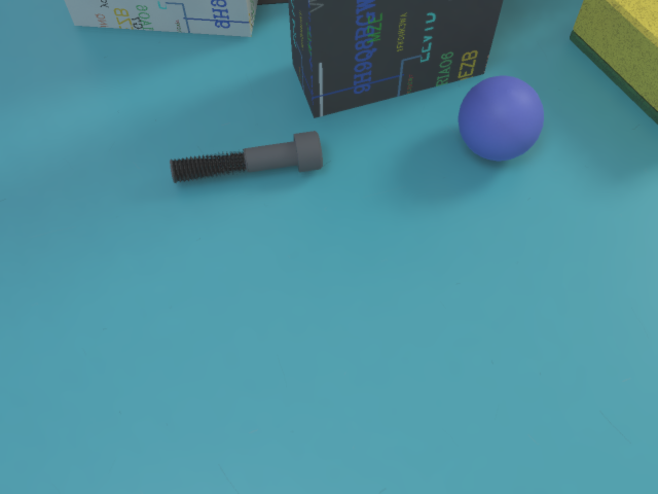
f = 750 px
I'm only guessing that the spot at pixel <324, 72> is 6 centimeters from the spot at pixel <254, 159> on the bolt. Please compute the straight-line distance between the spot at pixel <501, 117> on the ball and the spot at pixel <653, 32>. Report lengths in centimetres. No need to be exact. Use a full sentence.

As the crow flies, the spot at pixel <501, 117> on the ball to the spot at pixel <653, 32> is 9 centimeters.

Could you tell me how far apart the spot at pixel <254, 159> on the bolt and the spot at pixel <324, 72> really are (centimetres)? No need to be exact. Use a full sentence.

Measured point to point, the spot at pixel <254, 159> on the bolt and the spot at pixel <324, 72> are 5 centimeters apart.

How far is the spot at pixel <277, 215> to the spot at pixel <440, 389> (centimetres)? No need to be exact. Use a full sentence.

In the real scene, the spot at pixel <277, 215> and the spot at pixel <440, 389> are separated by 11 centimeters, point to point.

